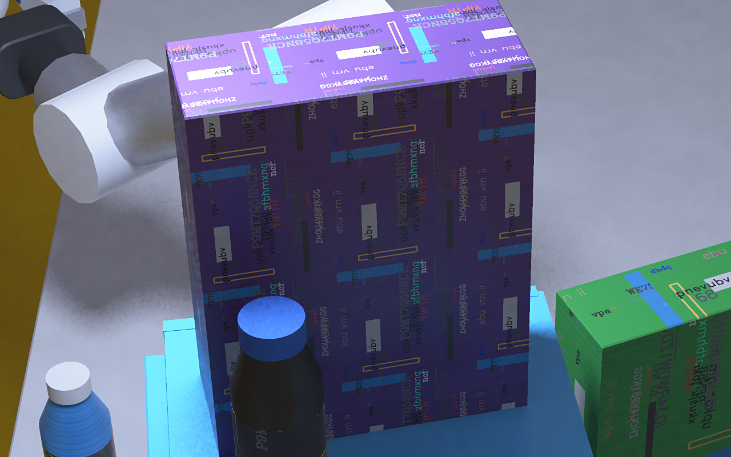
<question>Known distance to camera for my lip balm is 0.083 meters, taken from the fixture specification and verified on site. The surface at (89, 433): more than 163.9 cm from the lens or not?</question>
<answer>No.</answer>
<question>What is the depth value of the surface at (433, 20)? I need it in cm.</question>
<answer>89.9</answer>
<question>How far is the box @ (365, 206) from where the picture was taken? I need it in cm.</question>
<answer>88.7</answer>
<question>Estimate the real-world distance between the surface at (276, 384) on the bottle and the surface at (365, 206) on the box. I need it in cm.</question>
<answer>9.3</answer>
